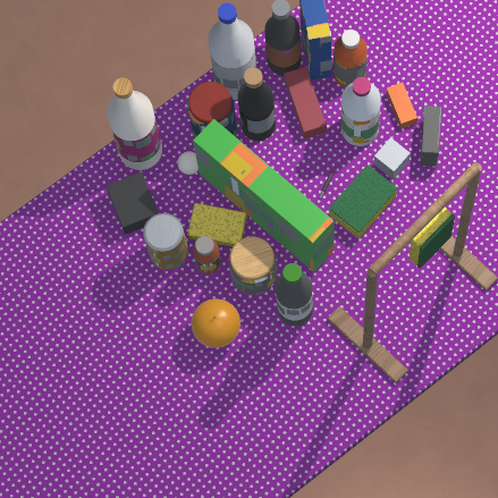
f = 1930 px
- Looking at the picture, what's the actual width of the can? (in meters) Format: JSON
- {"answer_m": 0.06}
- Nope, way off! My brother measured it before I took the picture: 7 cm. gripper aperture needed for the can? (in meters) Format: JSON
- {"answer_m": 0.07}
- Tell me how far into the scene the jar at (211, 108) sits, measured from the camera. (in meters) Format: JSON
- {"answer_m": 3.56}
